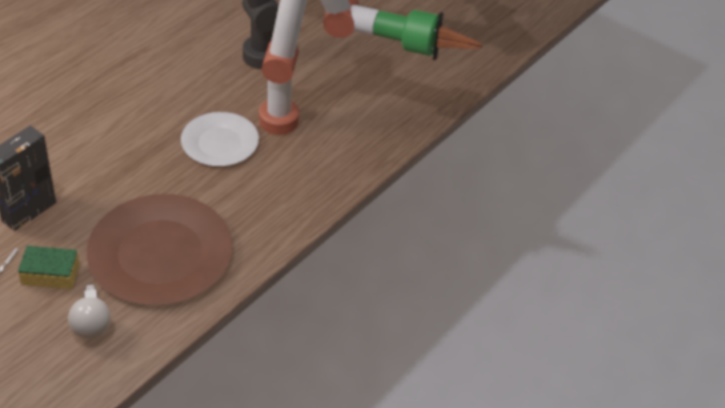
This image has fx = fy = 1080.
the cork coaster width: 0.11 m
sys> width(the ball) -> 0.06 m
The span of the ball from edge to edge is 0.06 m.
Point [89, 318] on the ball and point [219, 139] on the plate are 0.47 m apart.
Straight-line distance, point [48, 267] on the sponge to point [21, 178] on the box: 0.15 m.
